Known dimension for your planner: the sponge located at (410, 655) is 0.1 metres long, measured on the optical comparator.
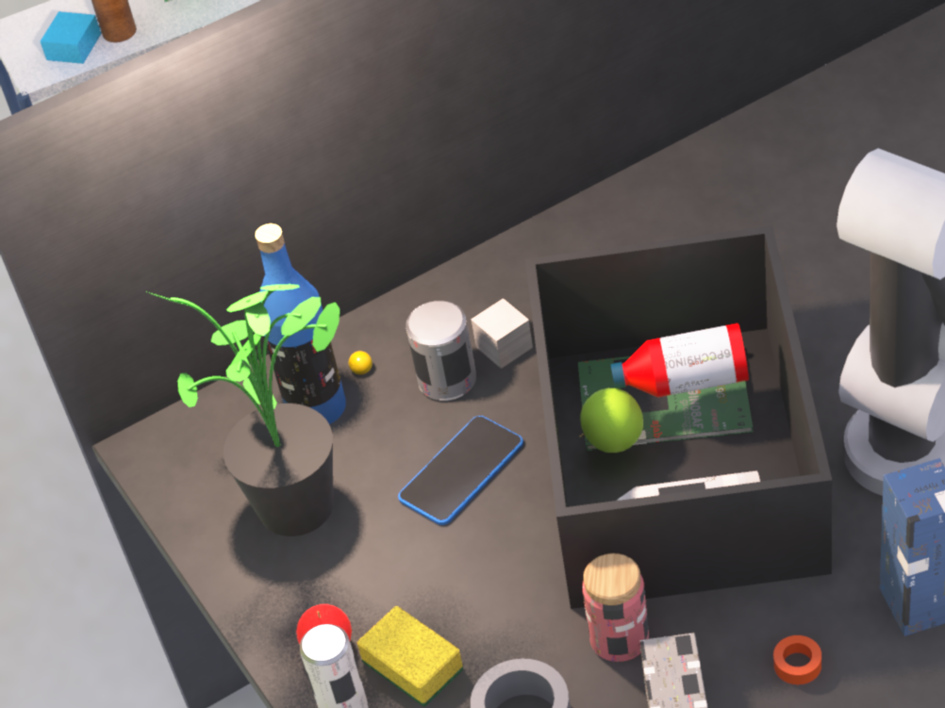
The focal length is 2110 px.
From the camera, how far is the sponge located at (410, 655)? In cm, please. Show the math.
Actual size = 10.0 cm, as given
Opposite edges: (372, 627), (448, 683)
Apparent size = √((448 - 372)² + (683 - 627)²) = 94 px
Depth = focal length · actual size / apparent size = 2110 · 10.0 / 94 = 224.5 cm
